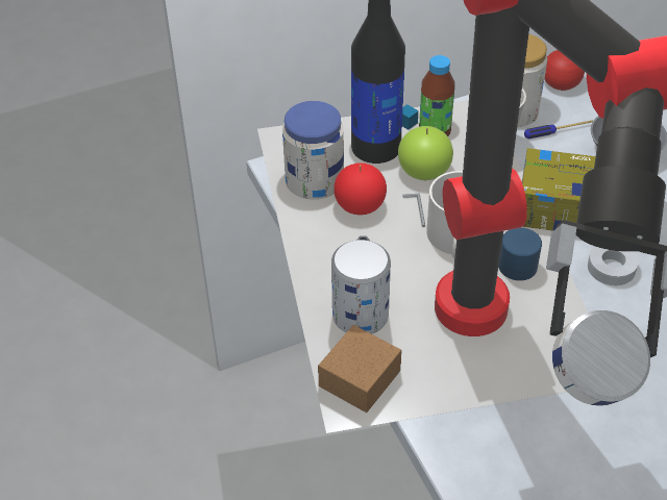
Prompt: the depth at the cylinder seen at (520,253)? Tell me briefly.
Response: The camera is 1.44 meters from the cylinder seen at (520,253).

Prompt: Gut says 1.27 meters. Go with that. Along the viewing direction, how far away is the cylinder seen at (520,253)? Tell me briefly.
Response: The cylinder seen at (520,253) sits about 1.44 meters away.

